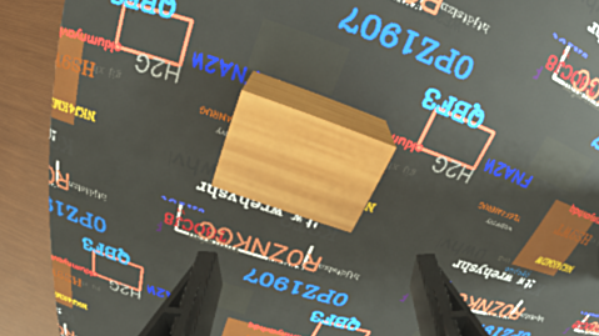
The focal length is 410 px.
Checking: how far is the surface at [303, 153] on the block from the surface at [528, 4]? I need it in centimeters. 14.2 cm.
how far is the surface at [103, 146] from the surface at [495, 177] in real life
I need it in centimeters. 23.8 cm.
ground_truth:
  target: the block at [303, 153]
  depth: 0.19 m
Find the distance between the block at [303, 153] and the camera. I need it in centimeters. 19 cm.
